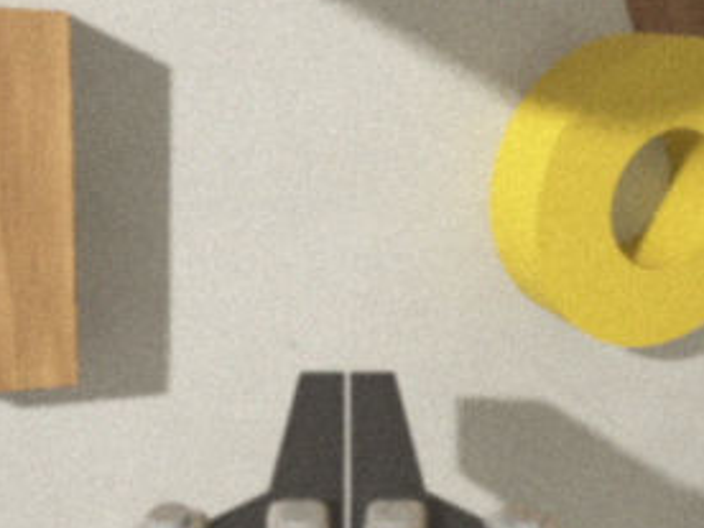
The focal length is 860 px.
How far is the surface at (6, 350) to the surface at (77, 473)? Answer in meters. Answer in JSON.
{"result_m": 0.039}

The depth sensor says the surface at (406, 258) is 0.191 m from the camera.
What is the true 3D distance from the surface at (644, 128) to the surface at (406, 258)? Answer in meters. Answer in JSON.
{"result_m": 0.057}

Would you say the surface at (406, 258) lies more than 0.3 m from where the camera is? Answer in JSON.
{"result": false}

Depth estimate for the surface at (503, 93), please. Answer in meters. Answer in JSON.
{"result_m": 0.188}

